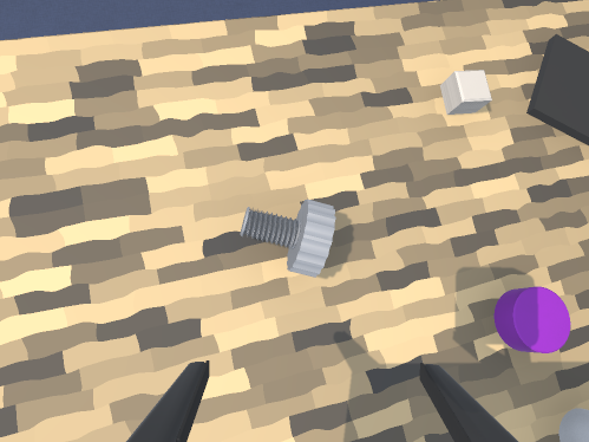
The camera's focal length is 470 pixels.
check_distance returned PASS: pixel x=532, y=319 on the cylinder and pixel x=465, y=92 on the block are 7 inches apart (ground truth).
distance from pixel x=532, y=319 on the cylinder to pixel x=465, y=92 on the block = 7 inches.
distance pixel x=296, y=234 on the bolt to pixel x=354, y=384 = 4 inches.
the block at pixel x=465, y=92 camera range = 15 inches.
